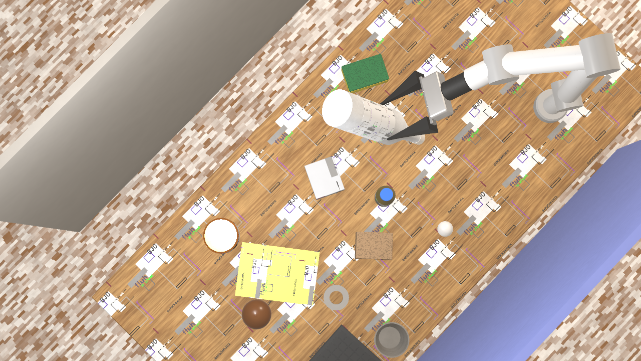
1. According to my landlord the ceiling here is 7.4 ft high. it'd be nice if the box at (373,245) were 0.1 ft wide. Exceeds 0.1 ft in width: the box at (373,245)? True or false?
True
